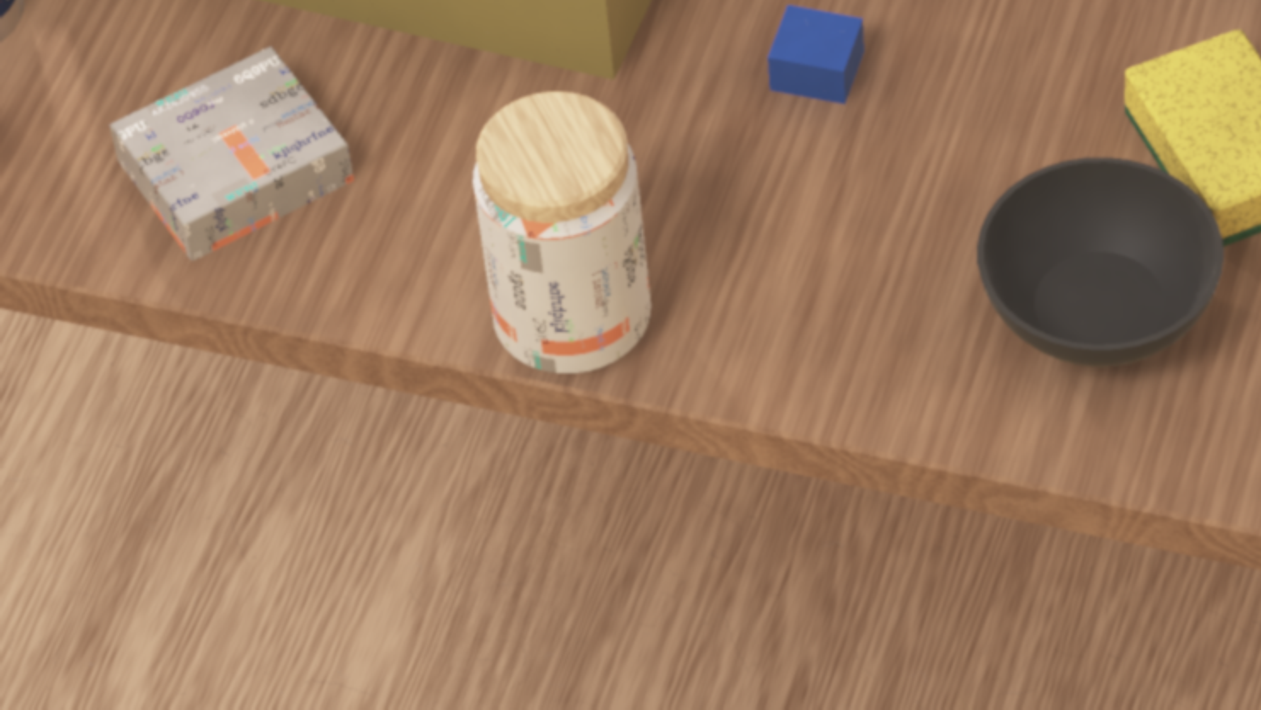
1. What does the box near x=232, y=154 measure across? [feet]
Measured across, the box near x=232, y=154 comes to 0.3 ft.
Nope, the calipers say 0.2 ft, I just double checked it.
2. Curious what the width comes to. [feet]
In reality, the box near x=232, y=154 is 0.2 ft wide.
